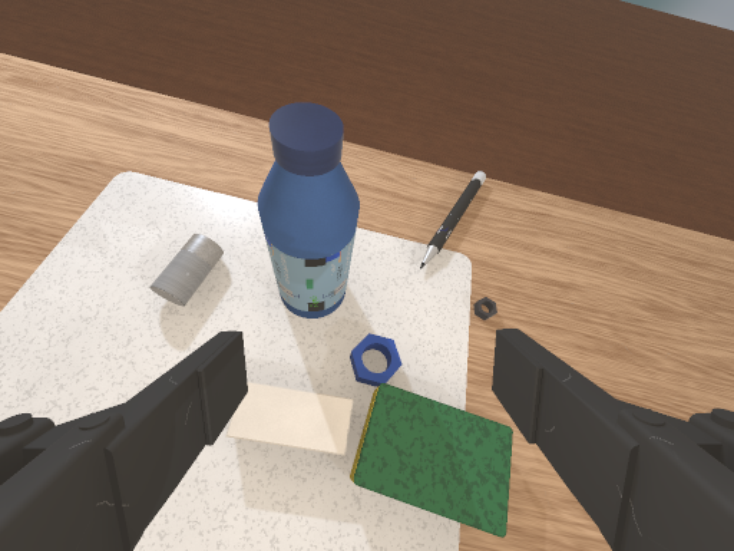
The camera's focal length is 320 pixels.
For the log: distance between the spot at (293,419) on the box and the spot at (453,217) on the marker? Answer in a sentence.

The 3D distance between the spot at (293,419) on the box and the spot at (453,217) on the marker comes to 220 mm.

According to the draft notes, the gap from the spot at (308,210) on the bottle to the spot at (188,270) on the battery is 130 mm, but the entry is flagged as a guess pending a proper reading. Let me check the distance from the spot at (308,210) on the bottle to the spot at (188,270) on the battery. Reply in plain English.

Straight-line distance, the spot at (308,210) on the bottle to the spot at (188,270) on the battery: 133 mm.

